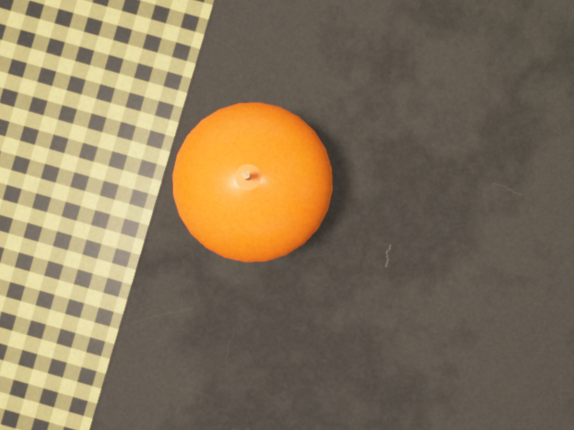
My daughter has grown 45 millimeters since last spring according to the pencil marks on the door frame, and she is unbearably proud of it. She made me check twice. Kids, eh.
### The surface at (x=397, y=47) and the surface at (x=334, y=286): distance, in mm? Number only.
110

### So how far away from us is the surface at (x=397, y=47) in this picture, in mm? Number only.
258

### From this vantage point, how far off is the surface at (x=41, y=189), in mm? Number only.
898

